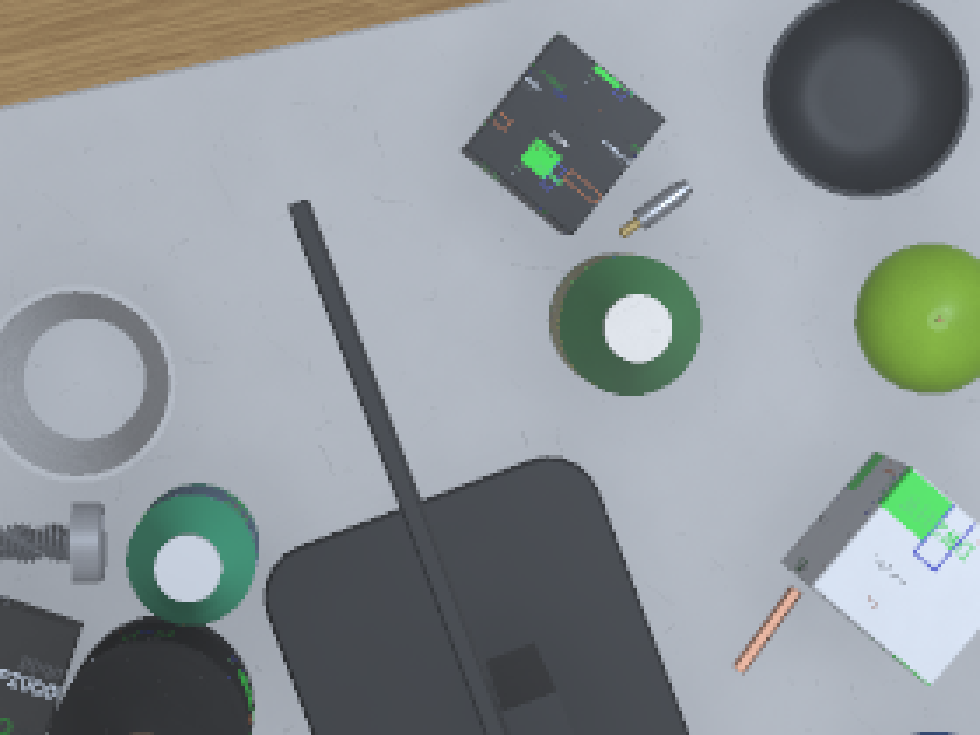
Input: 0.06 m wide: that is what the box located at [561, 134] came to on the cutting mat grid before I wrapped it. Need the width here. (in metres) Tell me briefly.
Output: 0.06 m
